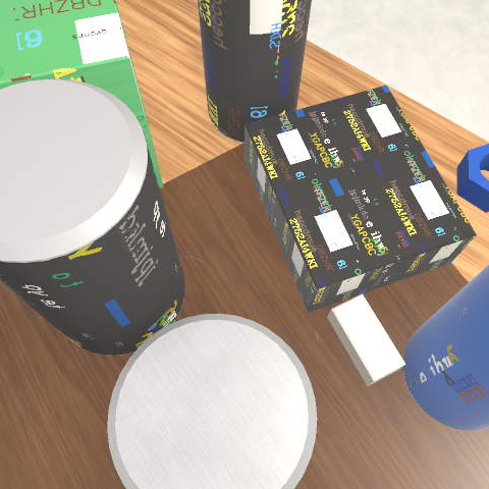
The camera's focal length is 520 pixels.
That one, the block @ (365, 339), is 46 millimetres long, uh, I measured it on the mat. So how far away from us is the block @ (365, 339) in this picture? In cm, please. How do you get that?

Physical span ≈ 4.6 cm (given)
Endpoints: (344, 302), (386, 375)
Span in the image = sqrt((386 - 344)^2 + (375 - 302)^2) = 84 px
Distance = focal length * physical span / span in the image = 520 * 4.6 / 84 = 28.5 cm
